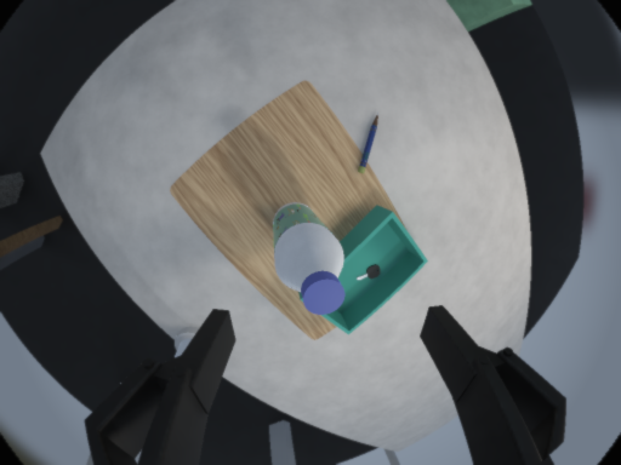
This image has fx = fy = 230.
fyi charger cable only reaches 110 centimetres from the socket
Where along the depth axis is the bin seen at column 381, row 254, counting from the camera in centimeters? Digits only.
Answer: 38.7
